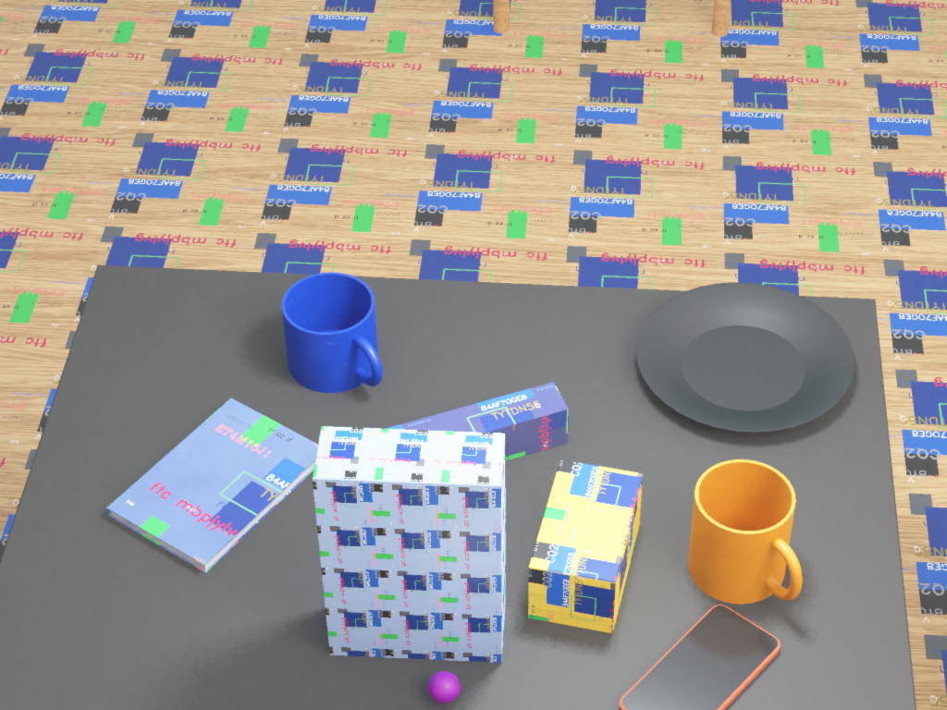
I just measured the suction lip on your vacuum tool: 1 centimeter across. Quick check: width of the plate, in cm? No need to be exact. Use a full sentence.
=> The width of the plate is 21 centimeters.
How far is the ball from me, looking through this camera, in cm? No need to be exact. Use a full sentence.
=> The distance from the camera to the ball is 162 centimeters.
